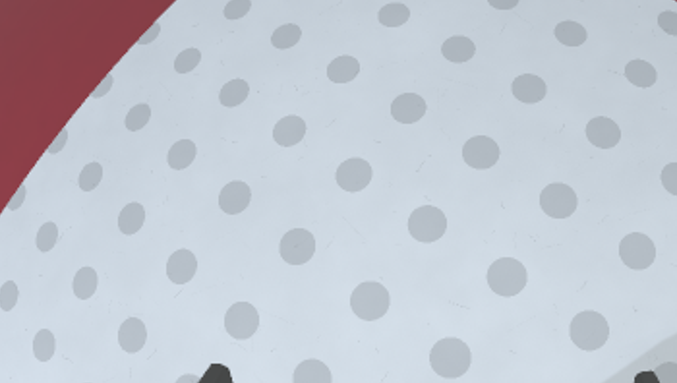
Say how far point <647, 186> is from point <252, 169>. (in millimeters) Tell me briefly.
220 mm
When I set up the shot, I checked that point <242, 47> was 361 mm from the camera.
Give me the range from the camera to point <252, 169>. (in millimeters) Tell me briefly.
325 mm from the camera.
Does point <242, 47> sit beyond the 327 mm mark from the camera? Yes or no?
yes
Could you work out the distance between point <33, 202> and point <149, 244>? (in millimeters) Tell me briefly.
109 mm
